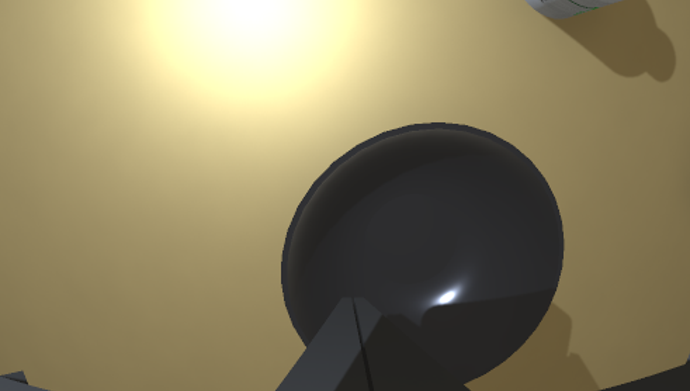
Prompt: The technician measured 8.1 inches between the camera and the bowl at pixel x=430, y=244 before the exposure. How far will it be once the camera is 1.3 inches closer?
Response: It works out to 6.8 inches.

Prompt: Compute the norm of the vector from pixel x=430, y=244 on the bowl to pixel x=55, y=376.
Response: 10.9 inches

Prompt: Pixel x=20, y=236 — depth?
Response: The camera is 7.9 inches from pixel x=20, y=236.

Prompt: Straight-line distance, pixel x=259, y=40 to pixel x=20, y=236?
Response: Straight line: 7.7 inches.

